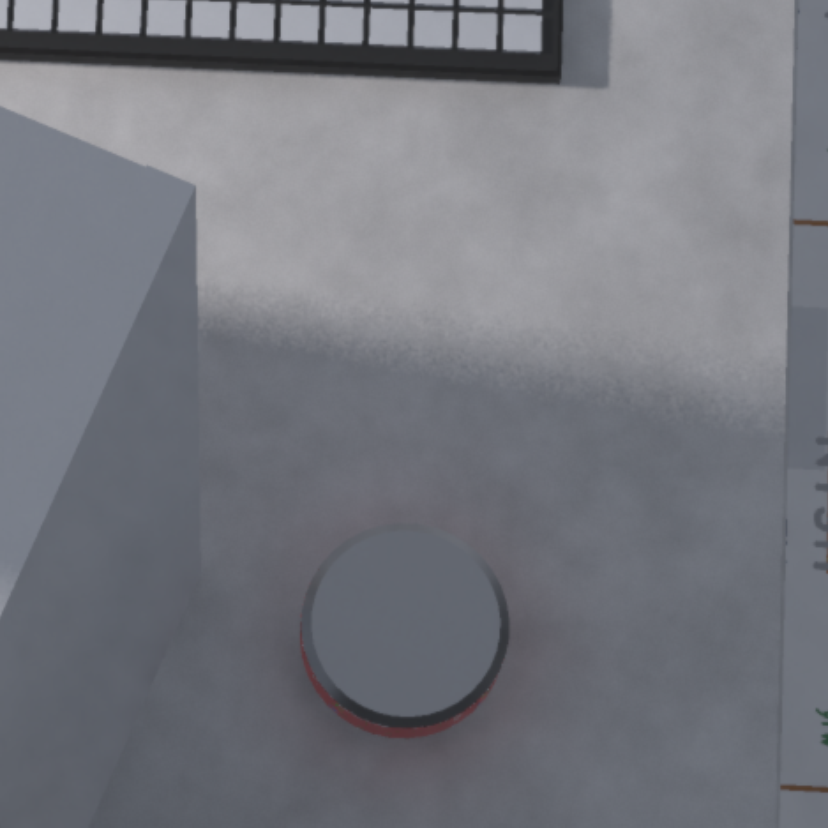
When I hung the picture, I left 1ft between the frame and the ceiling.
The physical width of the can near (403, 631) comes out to 0.3ft.
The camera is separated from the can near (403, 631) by 5.6ft.
